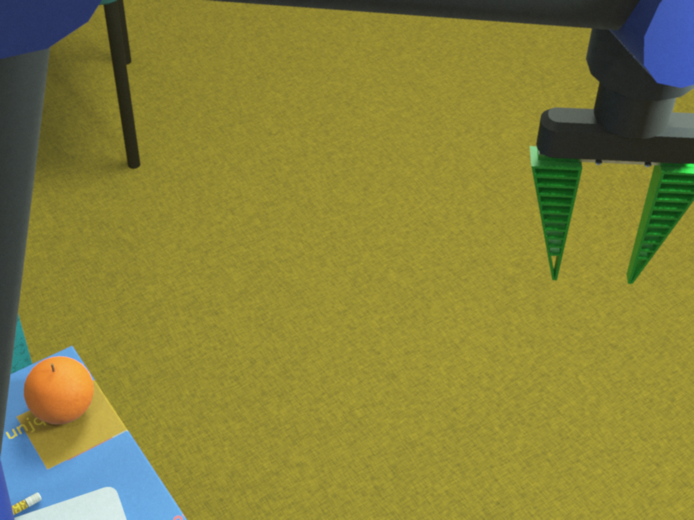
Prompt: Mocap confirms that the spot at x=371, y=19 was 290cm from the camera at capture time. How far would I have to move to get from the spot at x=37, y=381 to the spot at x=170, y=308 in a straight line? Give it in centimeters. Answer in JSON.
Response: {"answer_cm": 120.9}

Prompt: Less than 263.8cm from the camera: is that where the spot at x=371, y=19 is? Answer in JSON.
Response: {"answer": false}

